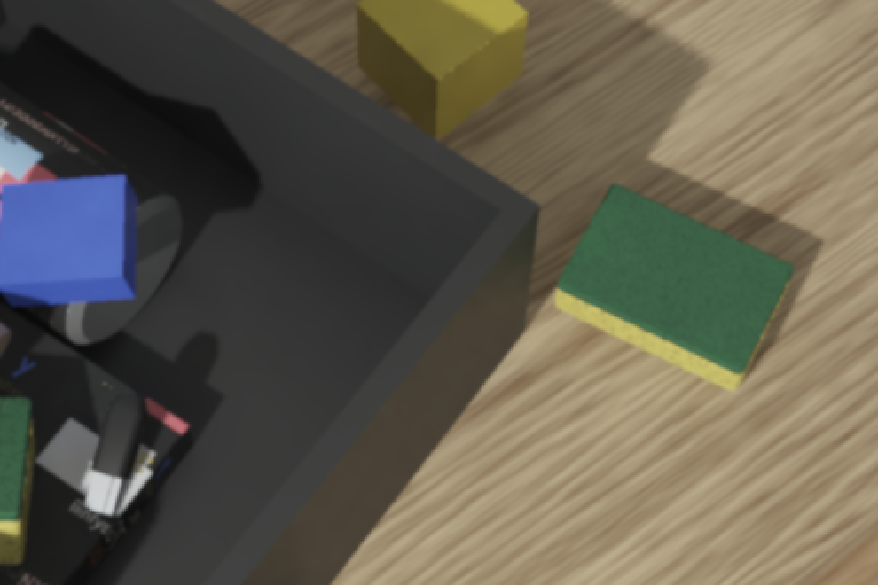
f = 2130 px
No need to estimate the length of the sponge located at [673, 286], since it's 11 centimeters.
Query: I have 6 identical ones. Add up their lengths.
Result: It works out to 66 centimeters.
